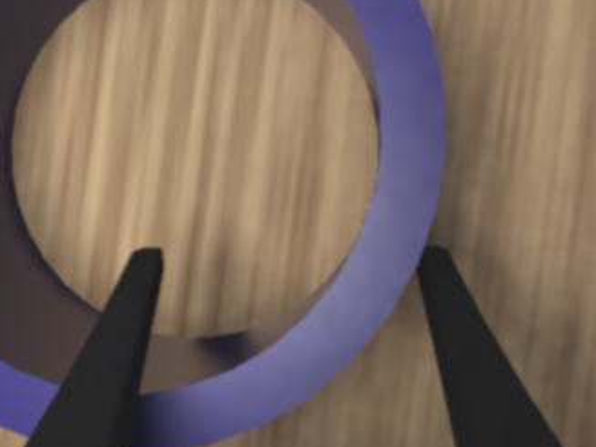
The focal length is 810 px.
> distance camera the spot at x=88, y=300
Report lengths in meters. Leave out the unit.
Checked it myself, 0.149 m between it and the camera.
0.149
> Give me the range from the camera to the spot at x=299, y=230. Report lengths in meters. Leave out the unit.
0.145
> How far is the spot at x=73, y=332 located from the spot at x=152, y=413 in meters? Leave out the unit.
0.032
